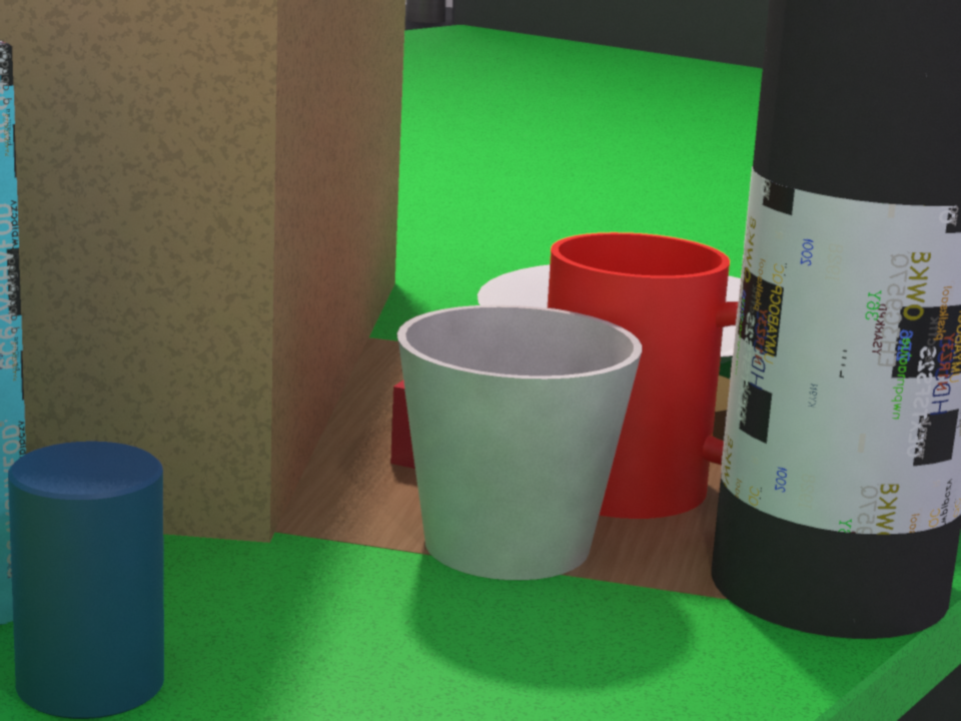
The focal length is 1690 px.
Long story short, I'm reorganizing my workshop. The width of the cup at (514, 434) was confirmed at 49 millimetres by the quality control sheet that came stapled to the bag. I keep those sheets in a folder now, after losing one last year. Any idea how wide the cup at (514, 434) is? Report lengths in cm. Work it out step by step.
Actual size = 4.9 cm (as stated)
So the width is 4.9 cm.
